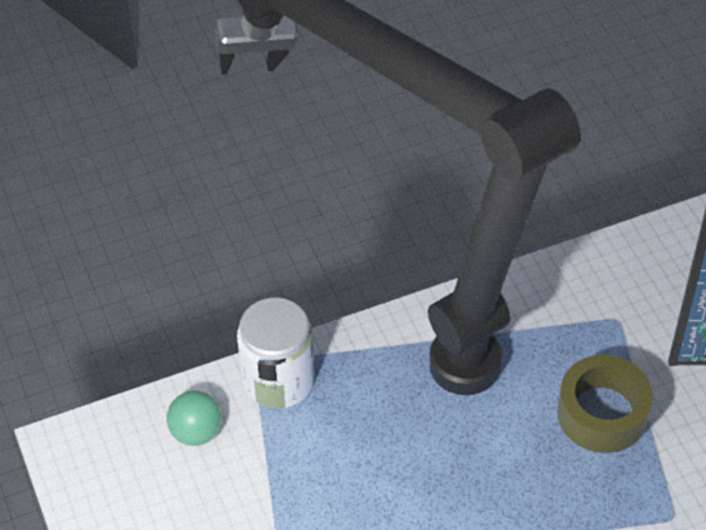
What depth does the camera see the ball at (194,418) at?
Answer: 7 ft
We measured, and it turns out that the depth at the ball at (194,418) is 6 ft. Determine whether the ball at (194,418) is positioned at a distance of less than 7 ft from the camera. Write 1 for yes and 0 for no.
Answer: 1
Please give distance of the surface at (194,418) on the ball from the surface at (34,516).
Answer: 3 ft
